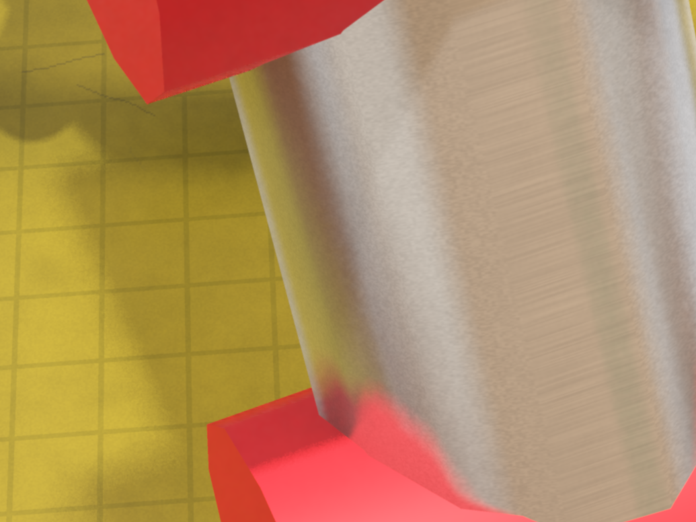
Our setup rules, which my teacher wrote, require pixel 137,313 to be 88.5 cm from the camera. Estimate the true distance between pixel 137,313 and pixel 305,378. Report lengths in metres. about 0.055 m
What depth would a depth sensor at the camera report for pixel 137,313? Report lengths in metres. about 0.791 m
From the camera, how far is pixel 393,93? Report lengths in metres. about 0.446 m
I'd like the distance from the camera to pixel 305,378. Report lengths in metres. about 0.773 m
